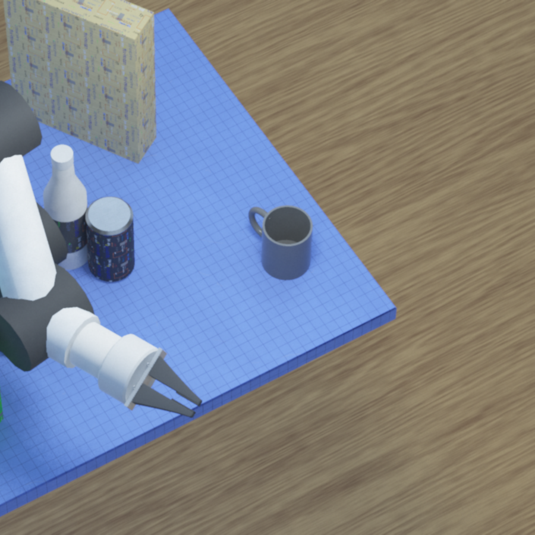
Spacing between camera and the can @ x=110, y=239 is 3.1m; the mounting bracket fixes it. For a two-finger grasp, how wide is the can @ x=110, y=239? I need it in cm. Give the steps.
Depth ≈ 310.0 cm (your figure)
Edges: (86, 240), (133, 238)
Size in the image = sqrt((133 - 86)^2 + (240 - 238)^2) = 47 px
Focal length ≈ 2580 px
Real size = depth * size in the image / focal length = 310.0 * 47 / 2580 = 5.6 cm
